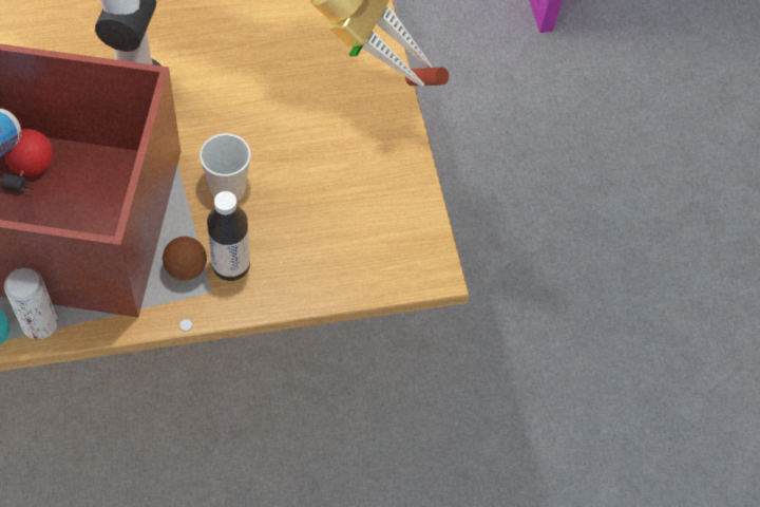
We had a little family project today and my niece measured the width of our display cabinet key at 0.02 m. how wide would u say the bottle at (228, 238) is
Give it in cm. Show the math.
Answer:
Depth ≈ 171.8 cm
Endpoints: (208, 237), (248, 234)
Apparent span = √((248 - 208)² + (237 - 234)²) = 40 px
Focal length ≈ 1200 px
Physical span = depth · apparent span / focal length = 171.8 · 40 / 1200 = 5.7 cm
